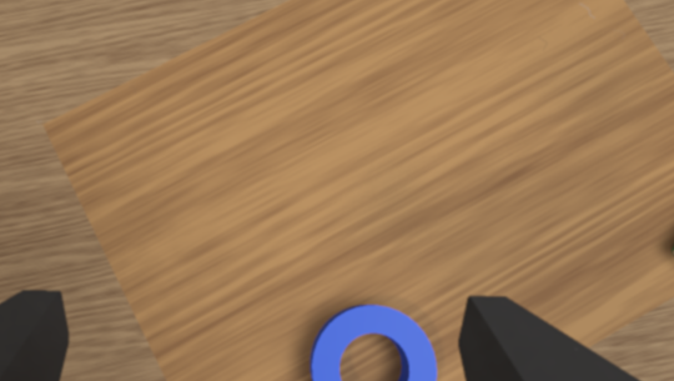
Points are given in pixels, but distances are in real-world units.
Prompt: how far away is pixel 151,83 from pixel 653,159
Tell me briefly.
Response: Around 10.3 inches.

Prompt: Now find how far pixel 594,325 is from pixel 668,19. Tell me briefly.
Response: About 6.6 inches, straight-line.

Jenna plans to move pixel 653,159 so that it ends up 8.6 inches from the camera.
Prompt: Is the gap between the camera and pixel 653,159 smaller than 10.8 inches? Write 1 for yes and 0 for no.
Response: 0

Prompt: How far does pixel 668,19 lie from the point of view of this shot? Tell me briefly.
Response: Pixel 668,19 sits about 14.4 inches away.

